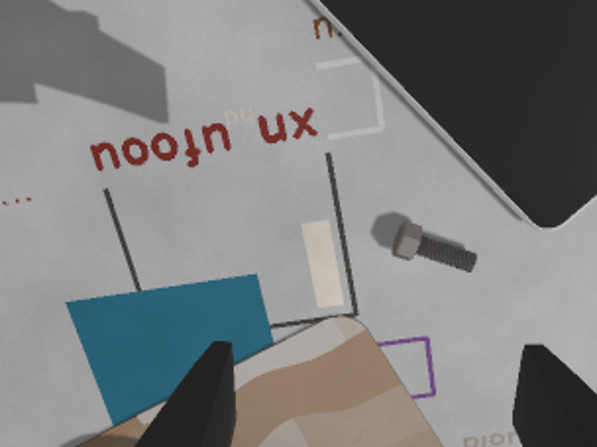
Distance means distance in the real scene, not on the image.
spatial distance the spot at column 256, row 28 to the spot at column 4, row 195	11 cm
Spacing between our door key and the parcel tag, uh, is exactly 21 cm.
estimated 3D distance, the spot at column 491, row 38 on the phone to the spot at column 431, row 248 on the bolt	7 cm
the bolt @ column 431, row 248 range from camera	22 cm
